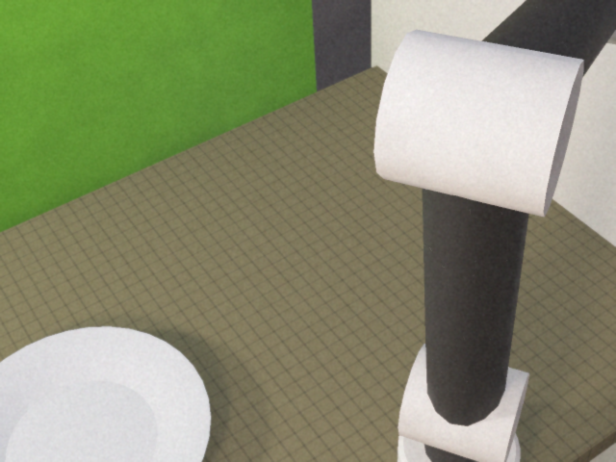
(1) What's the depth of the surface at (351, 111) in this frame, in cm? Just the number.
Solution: 114.4
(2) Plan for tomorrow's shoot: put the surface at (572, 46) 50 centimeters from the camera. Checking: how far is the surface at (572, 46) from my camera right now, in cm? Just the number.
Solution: 50.5
